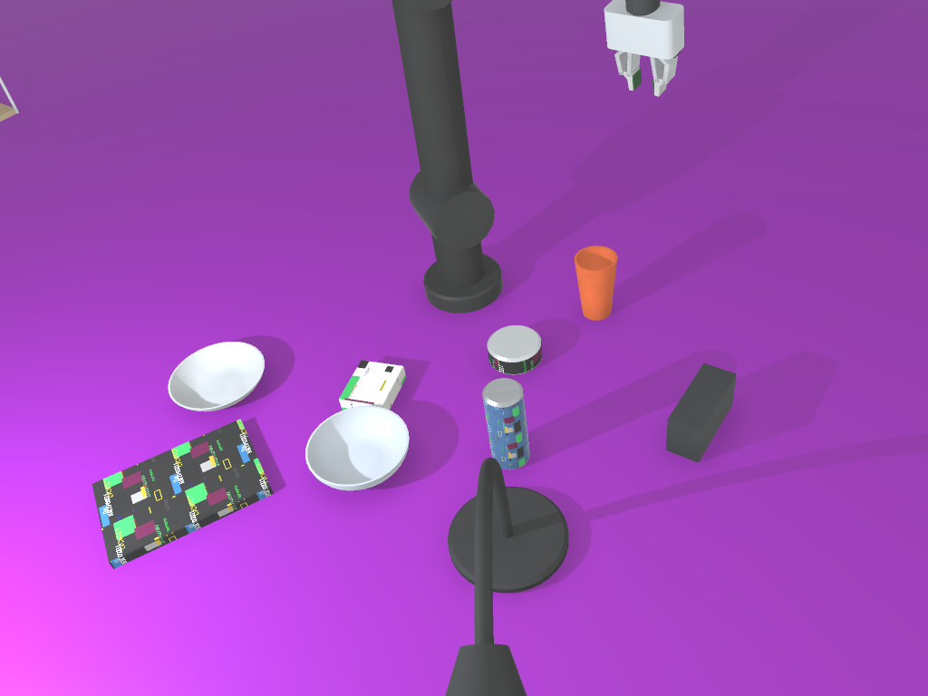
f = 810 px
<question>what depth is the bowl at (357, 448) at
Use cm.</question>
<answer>118.2 cm.</answer>
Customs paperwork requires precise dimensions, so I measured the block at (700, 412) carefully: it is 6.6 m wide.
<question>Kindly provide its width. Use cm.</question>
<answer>6.6 m can't be right. It looks like about 6.6 cm.</answer>
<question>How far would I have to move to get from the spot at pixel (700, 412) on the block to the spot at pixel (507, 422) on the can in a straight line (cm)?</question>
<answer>25.9 cm.</answer>
